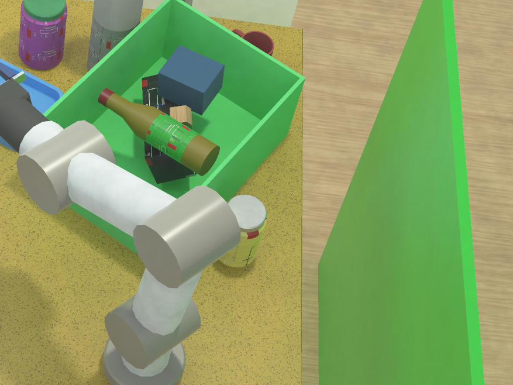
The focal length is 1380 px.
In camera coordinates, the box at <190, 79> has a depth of 2.44 m.
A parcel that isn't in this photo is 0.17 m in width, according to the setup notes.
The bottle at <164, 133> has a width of 0.06 m.
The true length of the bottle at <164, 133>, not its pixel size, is 0.24 m.
